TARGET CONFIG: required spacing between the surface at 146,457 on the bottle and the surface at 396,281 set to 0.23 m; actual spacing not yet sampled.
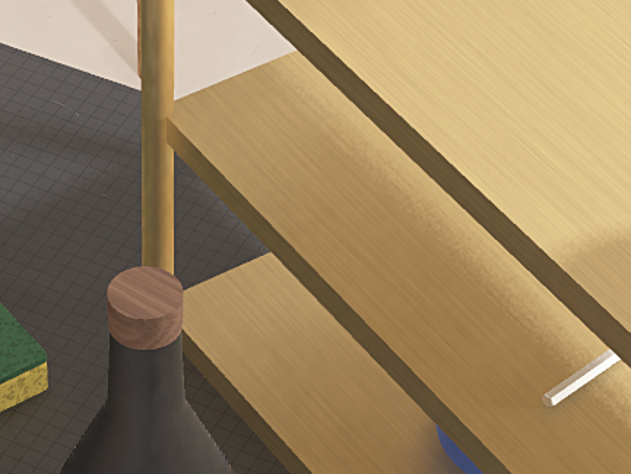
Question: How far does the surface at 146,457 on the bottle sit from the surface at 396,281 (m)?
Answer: ~0.22 m

